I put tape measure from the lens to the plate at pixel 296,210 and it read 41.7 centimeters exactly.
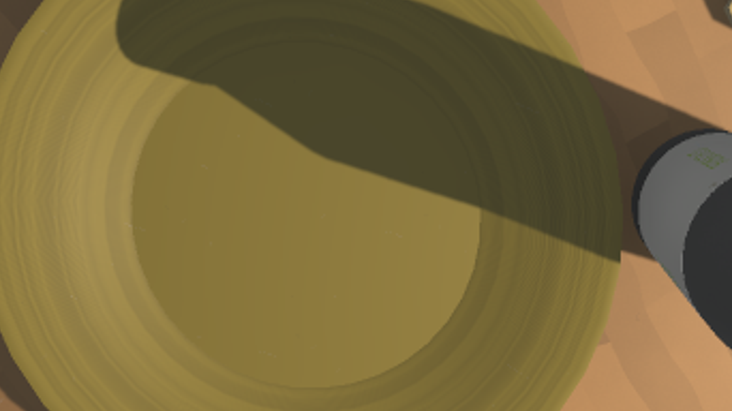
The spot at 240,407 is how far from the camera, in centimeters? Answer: About 42.8 cm.
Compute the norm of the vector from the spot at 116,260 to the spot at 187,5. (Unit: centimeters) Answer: About 10.7 cm.
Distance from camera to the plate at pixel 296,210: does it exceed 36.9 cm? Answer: Yes.
